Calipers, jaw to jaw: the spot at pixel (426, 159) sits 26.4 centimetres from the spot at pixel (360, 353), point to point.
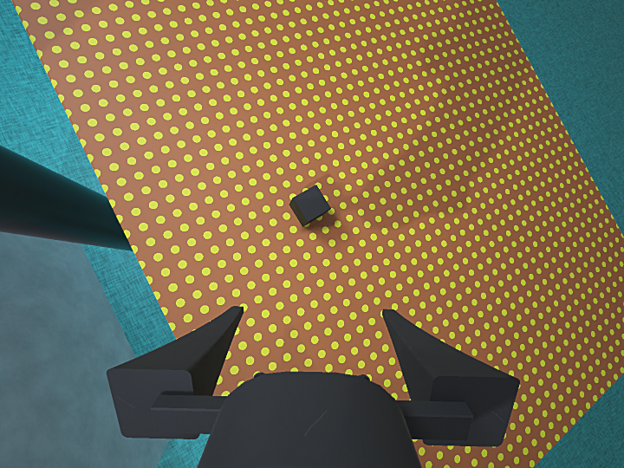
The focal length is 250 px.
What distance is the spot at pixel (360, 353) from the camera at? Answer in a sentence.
The distance from the camera to the spot at pixel (360, 353) is 28.7 centimetres.
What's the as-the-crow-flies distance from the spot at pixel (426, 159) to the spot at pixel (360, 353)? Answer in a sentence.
Taking depth into account, the spot at pixel (426, 159) and the spot at pixel (360, 353) are 26.4 centimetres apart.
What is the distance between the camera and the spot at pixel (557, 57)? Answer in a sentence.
The camera sees the spot at pixel (557, 57) at a depth of 163.9 centimetres.
